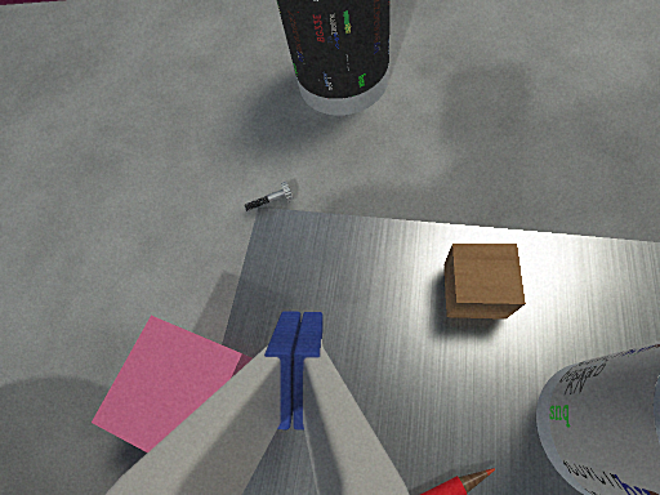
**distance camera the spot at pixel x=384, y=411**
18.3 cm

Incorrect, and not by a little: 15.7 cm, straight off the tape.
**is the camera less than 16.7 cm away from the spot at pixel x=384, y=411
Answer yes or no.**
yes

